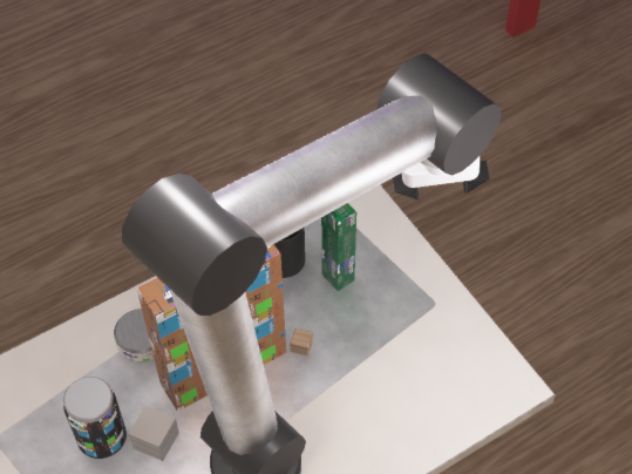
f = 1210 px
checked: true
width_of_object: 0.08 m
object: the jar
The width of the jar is 0.08 m.
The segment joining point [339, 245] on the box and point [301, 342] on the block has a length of 0.18 m.
